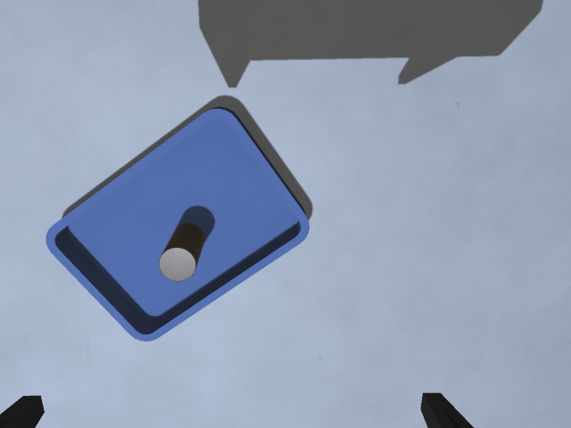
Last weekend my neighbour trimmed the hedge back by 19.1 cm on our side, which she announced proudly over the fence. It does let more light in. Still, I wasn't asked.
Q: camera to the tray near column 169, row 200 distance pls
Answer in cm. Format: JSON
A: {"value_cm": 28.9}
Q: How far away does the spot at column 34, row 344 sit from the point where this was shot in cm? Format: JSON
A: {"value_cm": 31.8}
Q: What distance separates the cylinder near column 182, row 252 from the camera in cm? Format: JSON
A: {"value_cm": 25.2}
